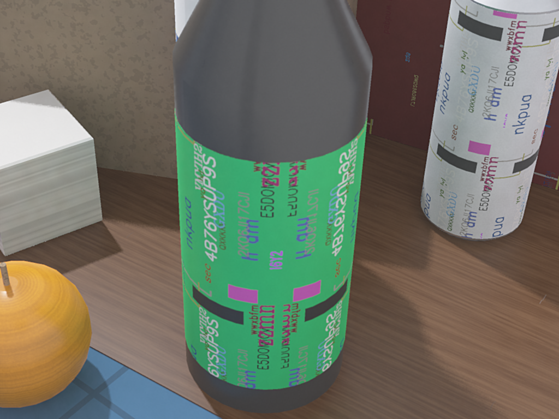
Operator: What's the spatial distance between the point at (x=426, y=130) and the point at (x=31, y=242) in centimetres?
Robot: 22.4 cm
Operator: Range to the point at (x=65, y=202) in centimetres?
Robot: 47.3 cm
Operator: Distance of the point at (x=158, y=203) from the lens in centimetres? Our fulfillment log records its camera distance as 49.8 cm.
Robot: 49.8 cm
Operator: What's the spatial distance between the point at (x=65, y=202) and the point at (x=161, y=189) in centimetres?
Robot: 6 cm
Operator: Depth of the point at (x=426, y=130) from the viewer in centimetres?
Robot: 53.3 cm
